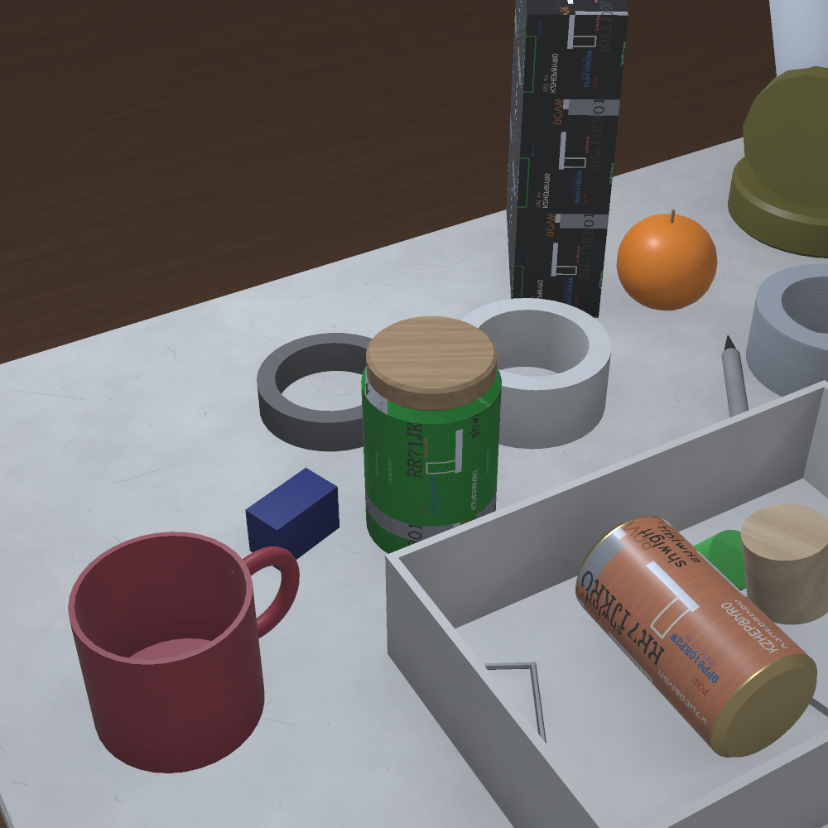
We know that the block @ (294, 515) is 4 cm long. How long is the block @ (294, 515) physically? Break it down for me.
Real size ~ 4.0 cm (from the question)
There's nothing to calculate: the length is 4.0 cm.
